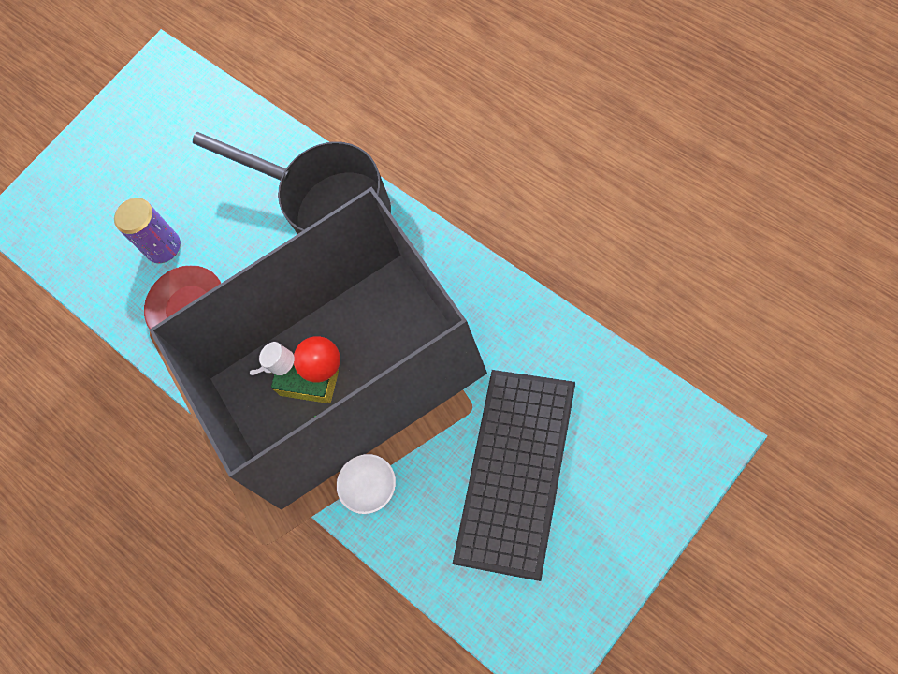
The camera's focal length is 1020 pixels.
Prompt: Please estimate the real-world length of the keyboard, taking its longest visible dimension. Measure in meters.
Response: 0.3 m or so.

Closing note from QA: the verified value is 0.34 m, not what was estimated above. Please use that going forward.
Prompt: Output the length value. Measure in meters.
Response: It's 0.34 m, as stated.

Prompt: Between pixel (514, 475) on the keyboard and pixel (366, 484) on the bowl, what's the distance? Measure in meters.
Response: 0.26 m

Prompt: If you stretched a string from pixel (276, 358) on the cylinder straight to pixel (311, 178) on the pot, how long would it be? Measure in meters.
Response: Straight line: 0.43 m.

